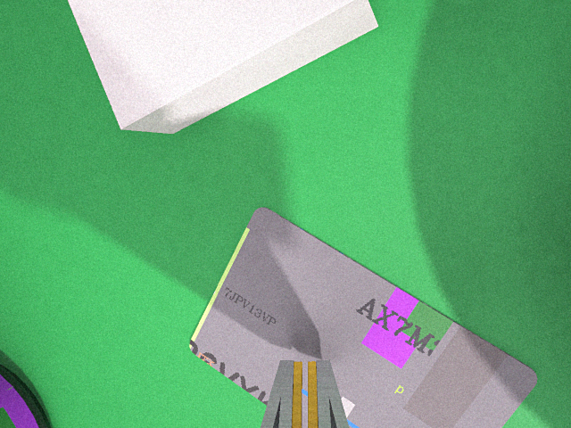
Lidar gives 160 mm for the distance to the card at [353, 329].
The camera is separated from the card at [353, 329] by 160 mm.
